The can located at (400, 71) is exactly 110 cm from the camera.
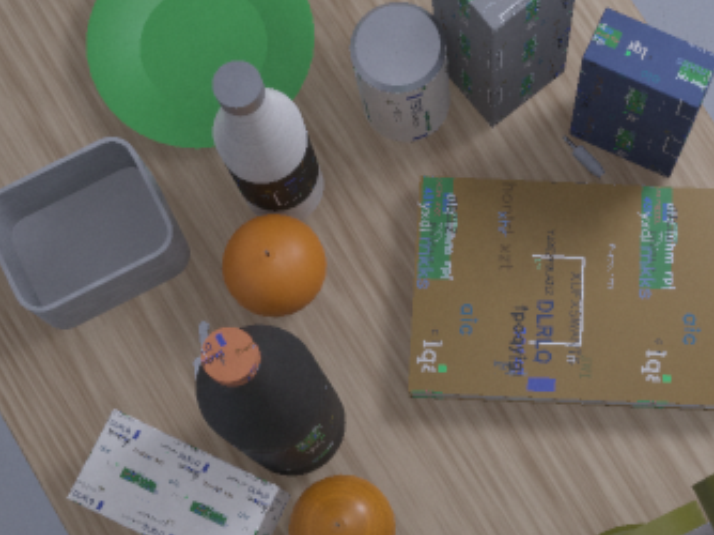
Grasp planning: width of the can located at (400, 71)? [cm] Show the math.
Depth: about 110.0 cm (from the question)
Edge pixels: (355, 75), (448, 68)
Apparent size = sqrt((448 - 355)^2 + (75 - 68)^2) = 93 px
Focal length: about 1620 px
Real size = depth * apparent size / focal length = 110.0 * 93 / 1620 = 6.3 cm
